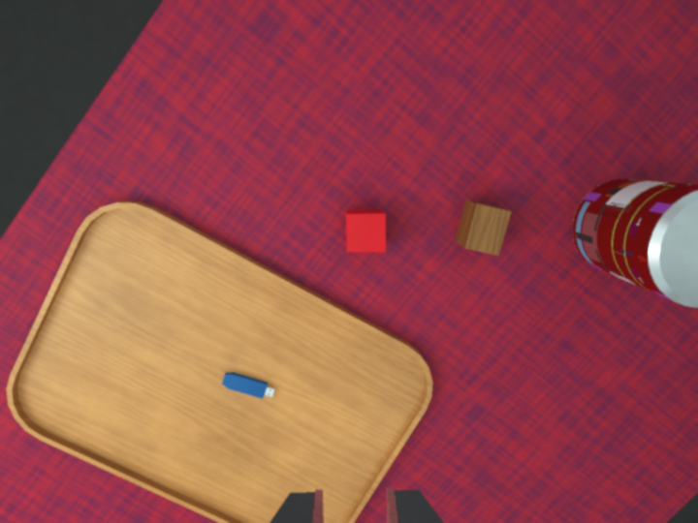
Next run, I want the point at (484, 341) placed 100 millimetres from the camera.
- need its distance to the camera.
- roughly 427 millimetres
